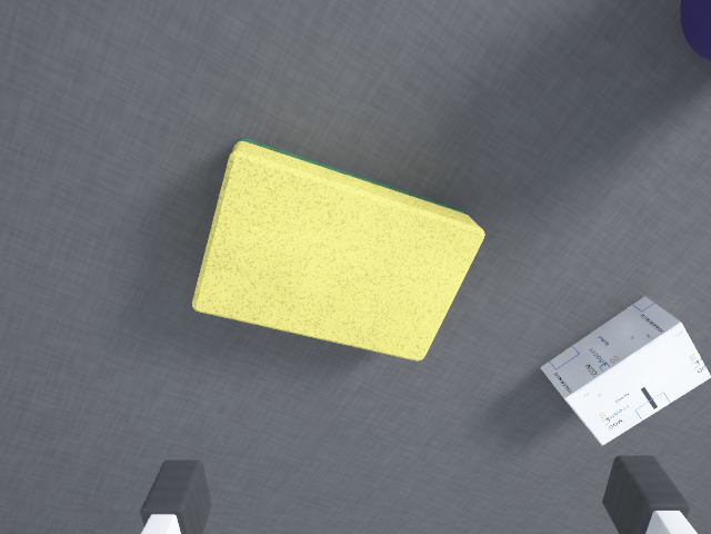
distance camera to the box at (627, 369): 25.6 cm
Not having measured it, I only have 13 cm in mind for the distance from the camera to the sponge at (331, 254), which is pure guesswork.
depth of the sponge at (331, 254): 20.3 cm
